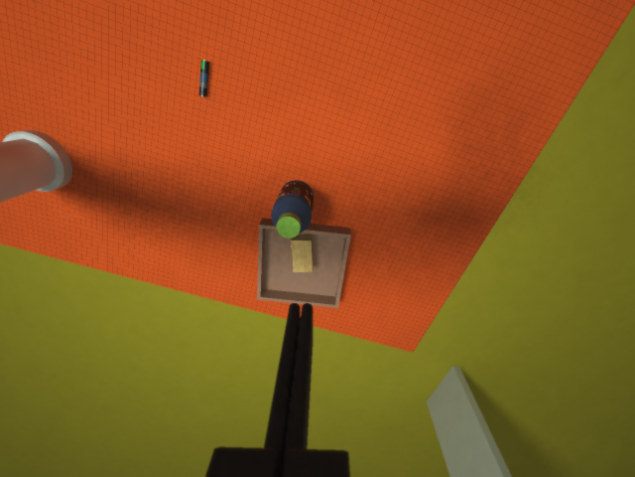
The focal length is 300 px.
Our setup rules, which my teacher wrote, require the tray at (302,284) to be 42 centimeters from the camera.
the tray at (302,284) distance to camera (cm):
56
